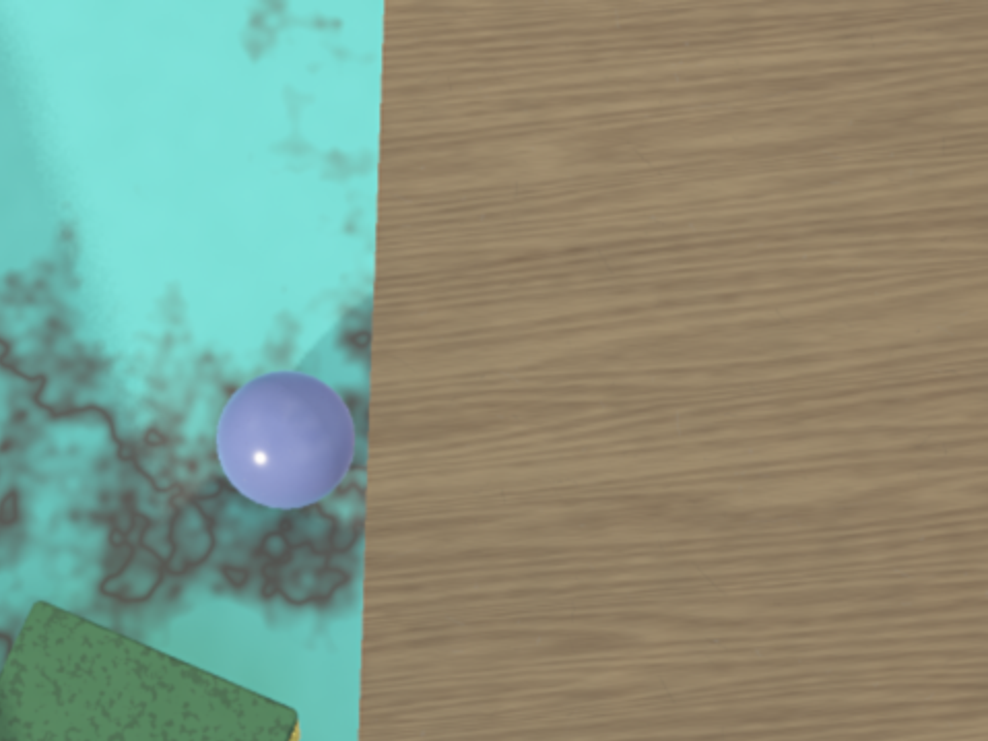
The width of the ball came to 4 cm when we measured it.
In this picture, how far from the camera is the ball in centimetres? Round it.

The ball sits 71 cm from the camera.

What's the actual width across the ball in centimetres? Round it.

The width of the ball is 4 cm.

